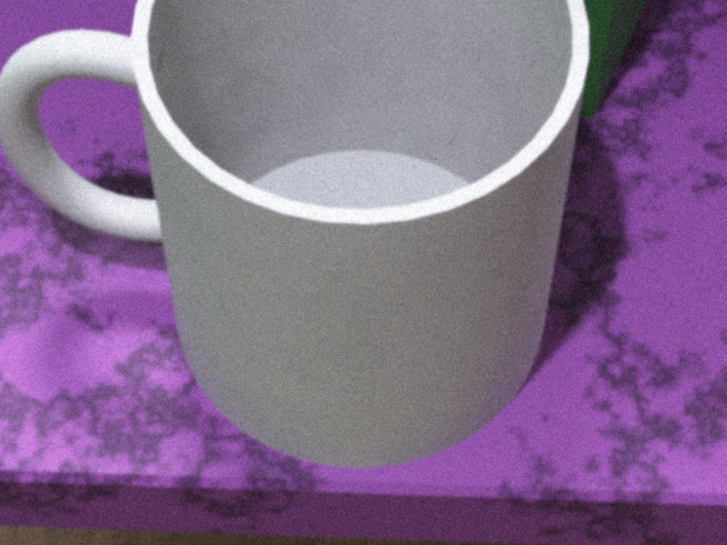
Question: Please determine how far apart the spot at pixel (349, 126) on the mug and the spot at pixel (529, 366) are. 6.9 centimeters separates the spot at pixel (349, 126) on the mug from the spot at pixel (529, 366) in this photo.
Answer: Based on your figure, 6.9 centimeters.

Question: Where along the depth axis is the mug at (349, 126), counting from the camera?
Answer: Depth: 42.6 centimeters.

